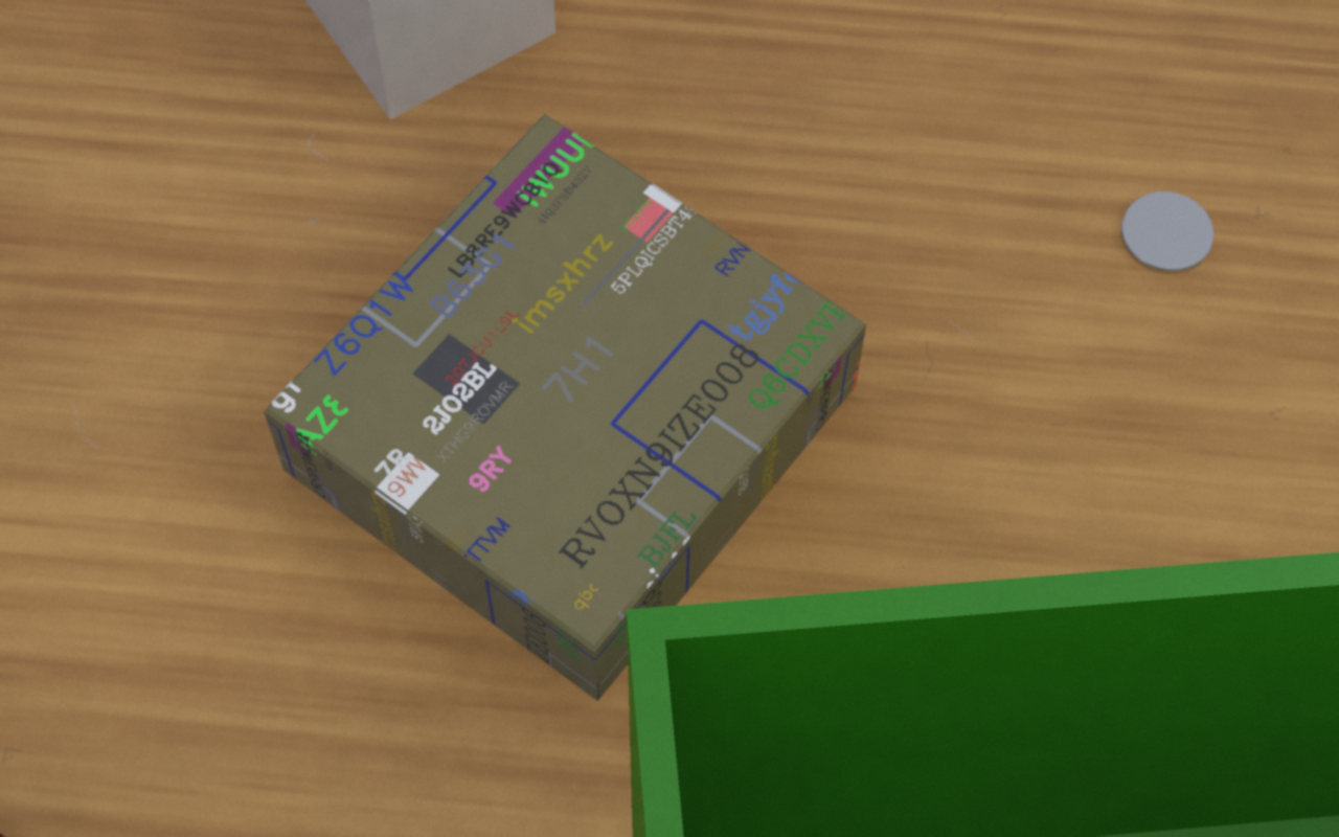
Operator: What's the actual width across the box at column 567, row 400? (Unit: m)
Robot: 0.081
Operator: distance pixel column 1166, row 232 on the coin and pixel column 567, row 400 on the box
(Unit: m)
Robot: 0.135
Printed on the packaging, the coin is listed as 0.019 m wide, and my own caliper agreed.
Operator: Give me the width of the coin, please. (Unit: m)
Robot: 0.019
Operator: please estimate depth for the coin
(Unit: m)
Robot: 0.482
